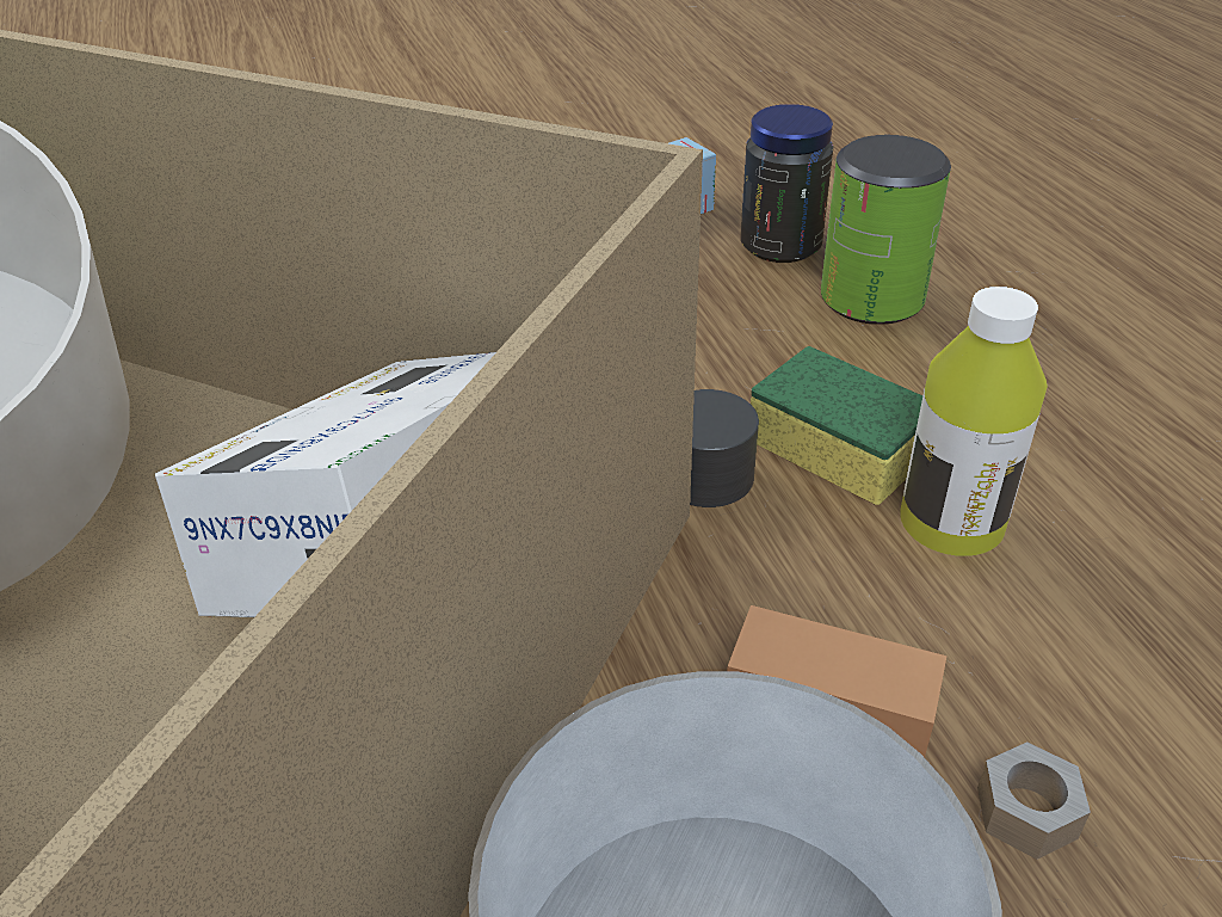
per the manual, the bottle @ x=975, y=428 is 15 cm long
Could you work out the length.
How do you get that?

Actual size ≈ 15.0 cm (given)
There's nothing to calculate: the length is 15.0 cm.
